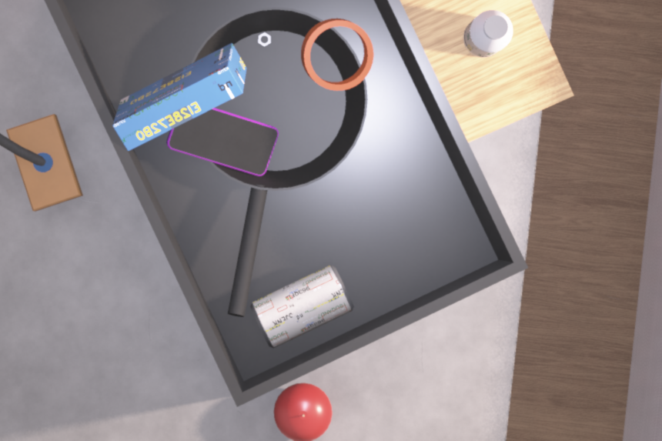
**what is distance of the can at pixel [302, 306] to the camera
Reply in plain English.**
It's about 260 centimeters away.

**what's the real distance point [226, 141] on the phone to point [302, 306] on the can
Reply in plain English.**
Roughly 24 centimeters.

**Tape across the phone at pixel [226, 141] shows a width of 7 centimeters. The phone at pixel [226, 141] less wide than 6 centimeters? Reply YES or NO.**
NO

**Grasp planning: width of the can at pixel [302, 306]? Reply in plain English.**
7 centimeters wide.

